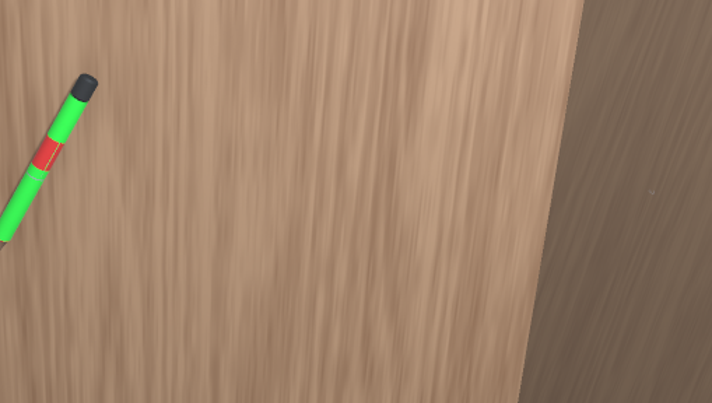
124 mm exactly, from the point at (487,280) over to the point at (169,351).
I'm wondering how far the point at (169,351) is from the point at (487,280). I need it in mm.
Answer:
124 mm
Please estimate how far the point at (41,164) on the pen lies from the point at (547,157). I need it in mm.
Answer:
around 179 mm
